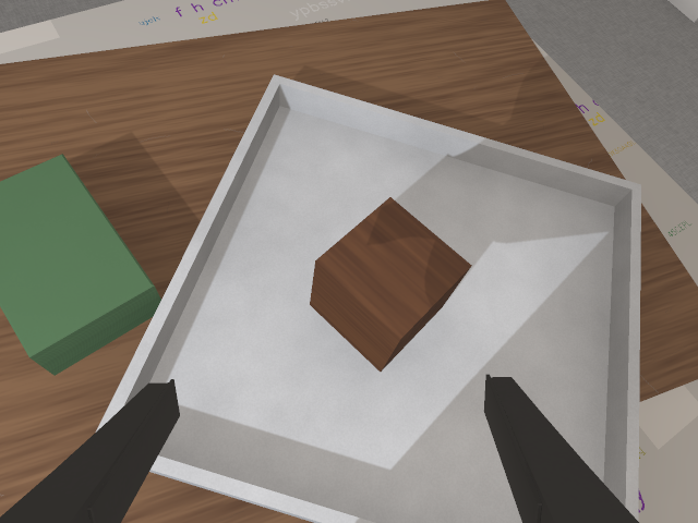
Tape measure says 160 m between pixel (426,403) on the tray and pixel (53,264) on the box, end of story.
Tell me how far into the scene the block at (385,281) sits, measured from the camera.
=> 206 millimetres
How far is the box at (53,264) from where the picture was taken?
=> 215 millimetres
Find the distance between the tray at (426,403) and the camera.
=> 231 millimetres
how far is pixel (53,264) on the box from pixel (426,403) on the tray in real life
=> I think there's been a mix-up: it looks like 165 millimetres, not 160 m.
